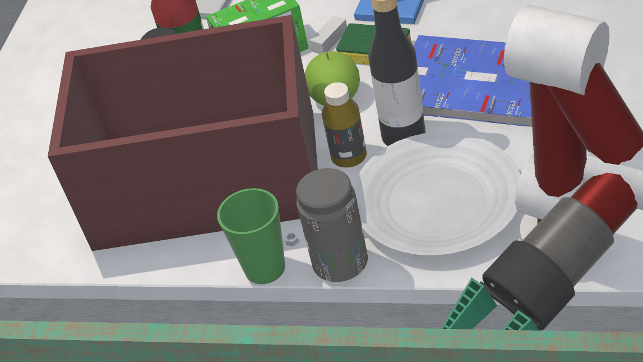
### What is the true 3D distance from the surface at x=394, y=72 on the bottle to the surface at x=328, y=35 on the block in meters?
roughly 0.283 m

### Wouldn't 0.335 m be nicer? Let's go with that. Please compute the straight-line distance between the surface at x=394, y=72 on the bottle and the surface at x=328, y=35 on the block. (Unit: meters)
roughly 0.283 m

